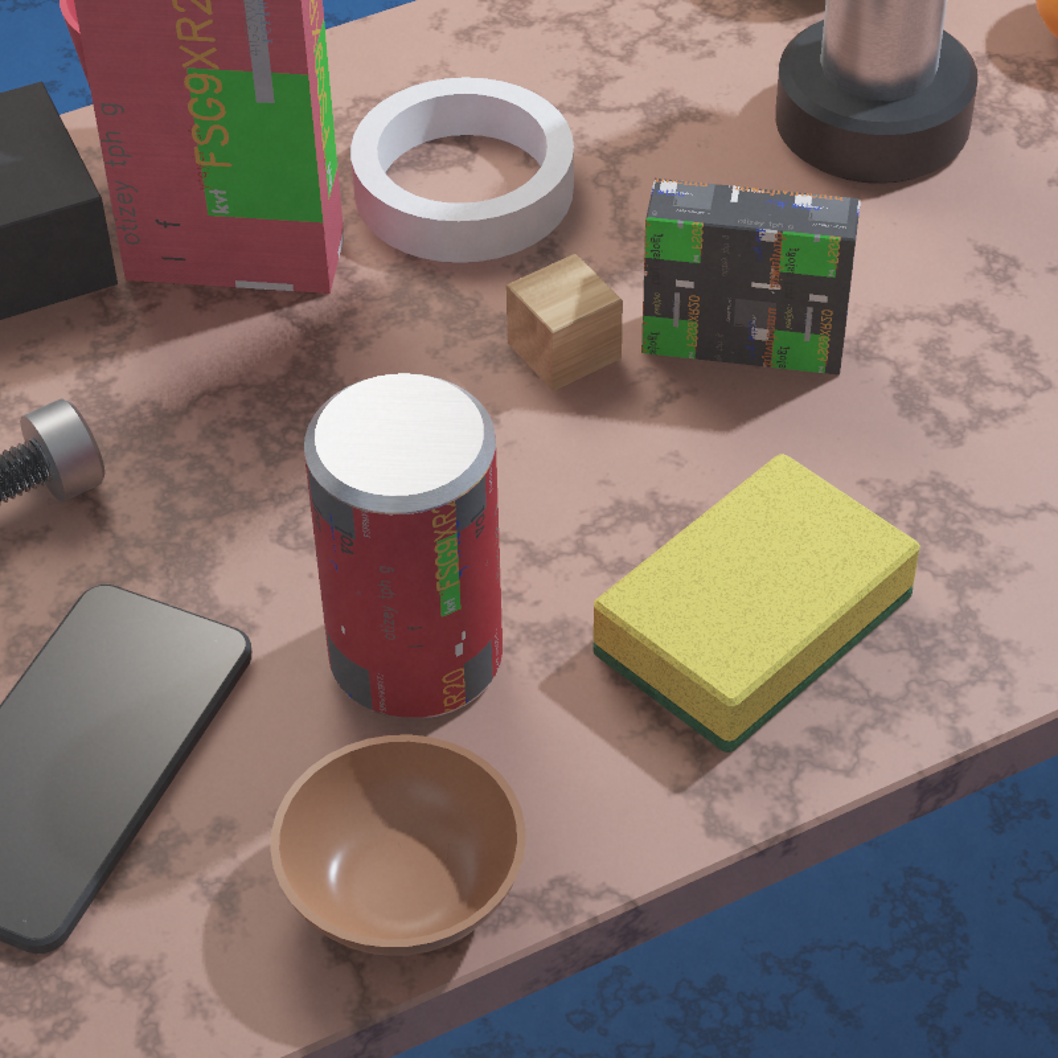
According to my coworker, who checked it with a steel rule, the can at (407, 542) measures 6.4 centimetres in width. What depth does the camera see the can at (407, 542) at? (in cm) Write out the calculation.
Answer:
Actual size = 6.4 cm (from the question)
Edges: (317, 549), (499, 543)
Size in the image = sqrt((499 - 317)**2 + (549 - 543)**2) = 182 px
Focal length ~ 2440 px
Distance from the camera = focal length * actual size / size in the image = 2440 * 6.4 / 182 = 85.8 cm
